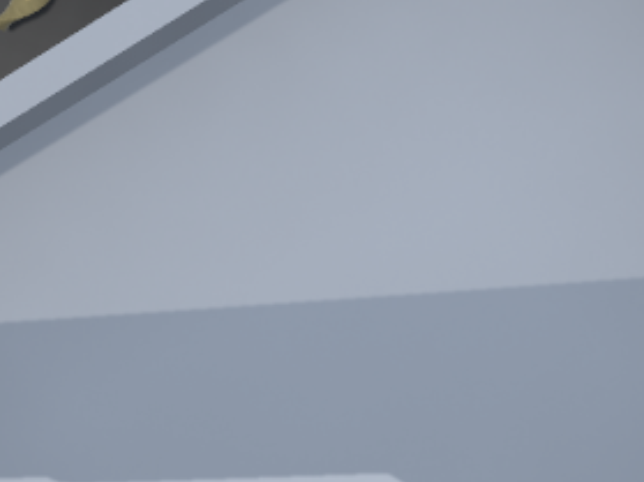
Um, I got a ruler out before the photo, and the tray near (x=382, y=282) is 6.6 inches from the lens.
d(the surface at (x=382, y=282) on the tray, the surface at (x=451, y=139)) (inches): 1
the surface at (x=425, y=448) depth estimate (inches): 6.8
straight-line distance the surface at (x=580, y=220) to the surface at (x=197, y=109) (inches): 2.5
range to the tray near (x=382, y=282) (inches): 6.6
